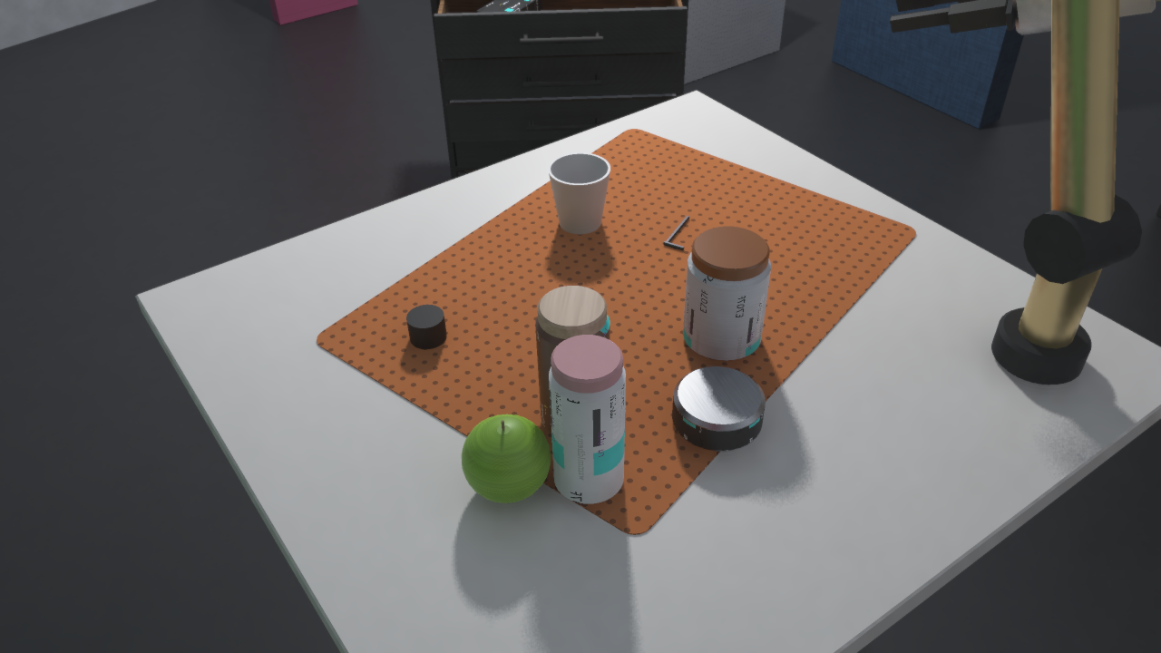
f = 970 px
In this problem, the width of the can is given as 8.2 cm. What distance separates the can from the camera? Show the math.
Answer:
True size ~ 8.2 cm (from the question)
Opposite edges: (673, 404), (763, 412)
Apparent size = sqrt((763 - 673)**2 + (412 - 404)**2) = 90 px
Depth = focal length * true size / apparent size = 970 * 8.2 / 90 = 88.4 cm
